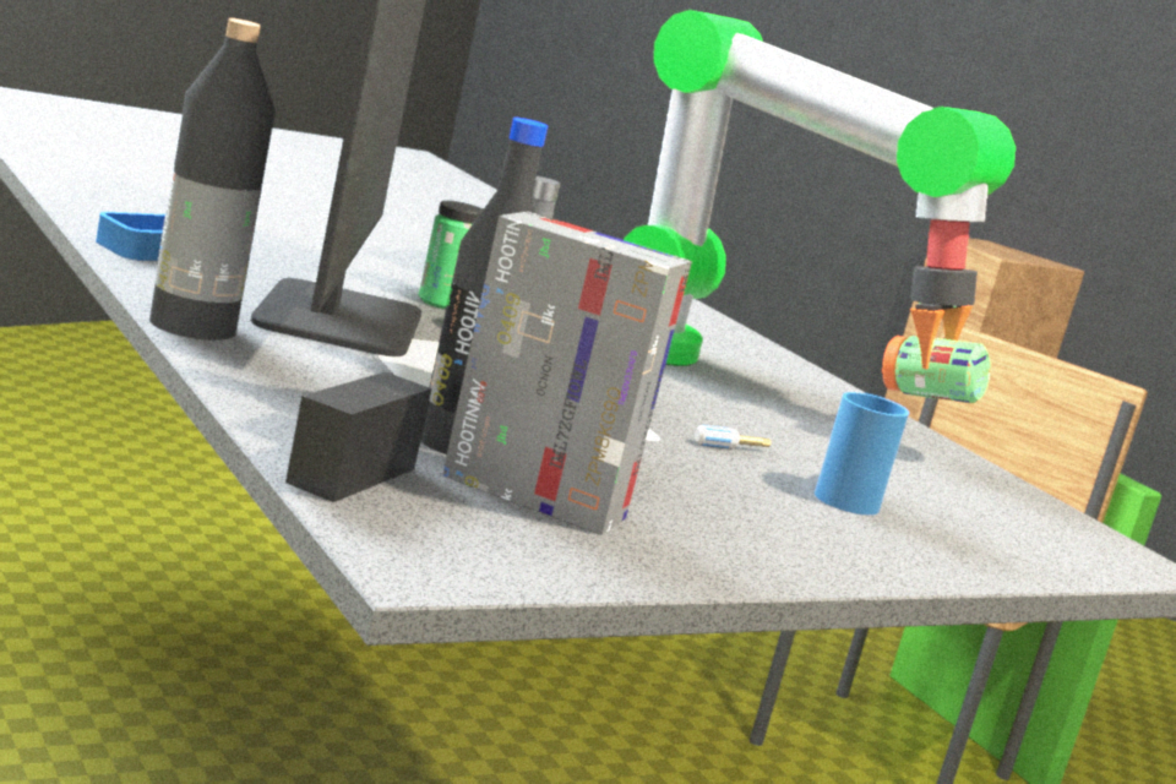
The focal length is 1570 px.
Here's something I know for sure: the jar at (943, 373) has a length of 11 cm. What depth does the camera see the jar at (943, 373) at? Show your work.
True span = 11.0 cm (your figure)
Edge pixels: (883, 362), (989, 375)
Apparent span = sqrt((989 - 883)^2 + (375 - 362)^2) = 107 px
Distance from the camera = focal length * true span / apparent span = 1570 * 11.0 / 107 = 161.4 cm
